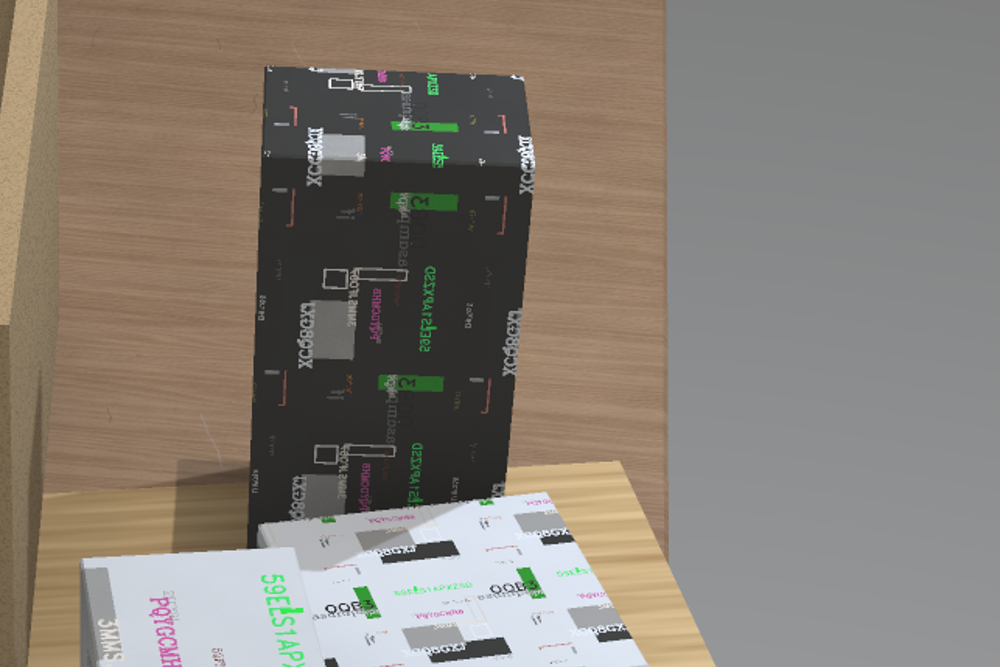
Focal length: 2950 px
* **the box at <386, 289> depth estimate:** 38.8 inches.
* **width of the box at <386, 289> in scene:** 3.5 inches.
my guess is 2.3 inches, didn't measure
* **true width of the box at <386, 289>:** 3.5 inches.
